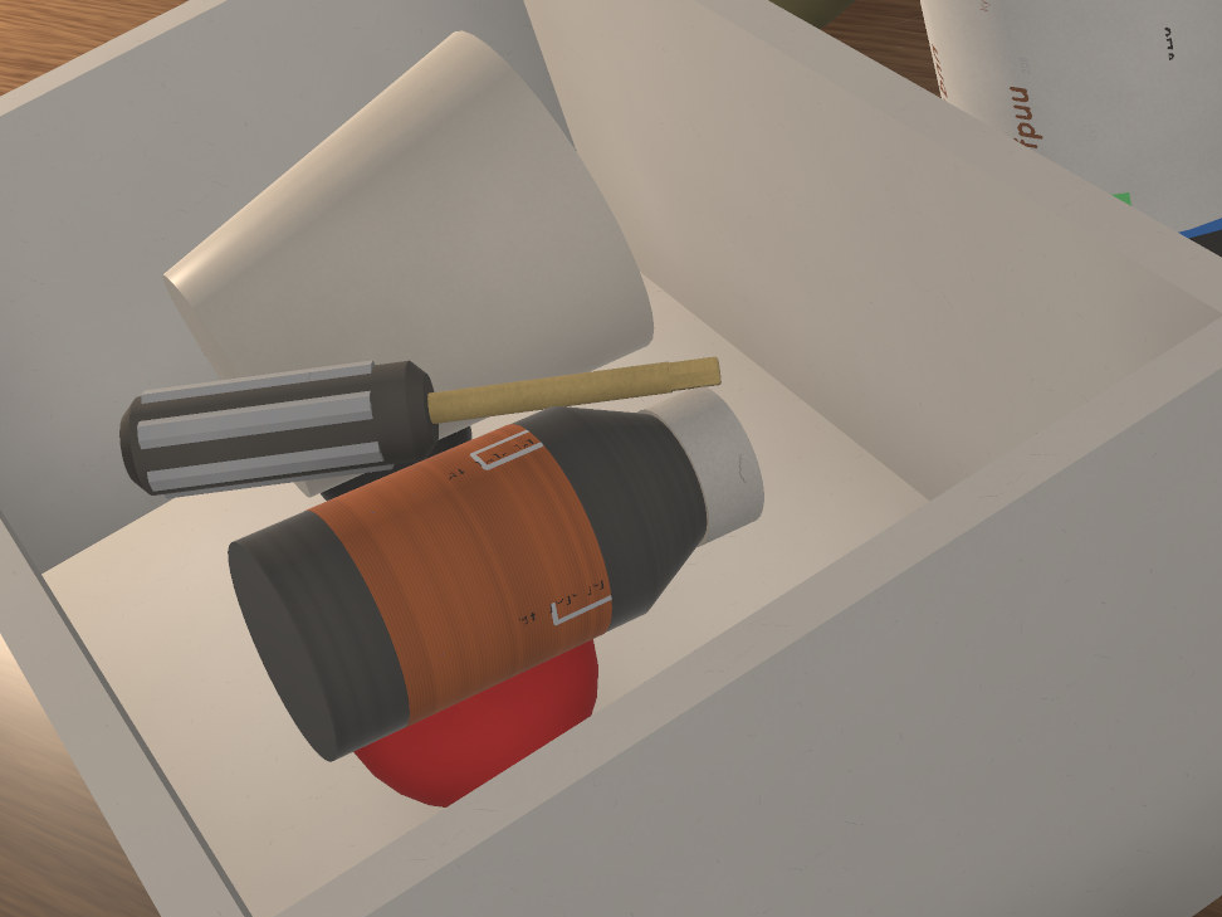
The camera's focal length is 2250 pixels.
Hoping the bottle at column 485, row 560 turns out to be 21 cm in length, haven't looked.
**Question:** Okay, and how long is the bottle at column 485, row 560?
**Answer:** 10.4 cm

